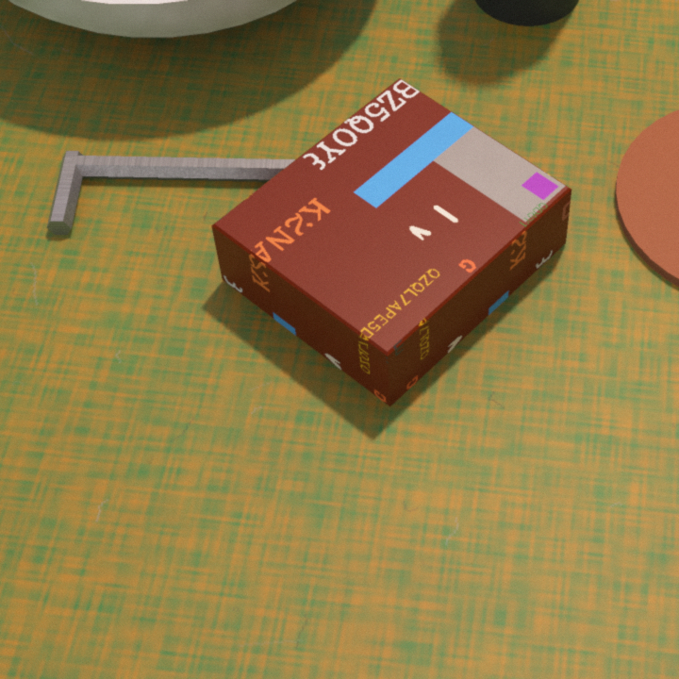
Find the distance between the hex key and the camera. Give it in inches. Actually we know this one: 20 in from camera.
20 in
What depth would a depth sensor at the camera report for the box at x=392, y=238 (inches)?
18.2 in
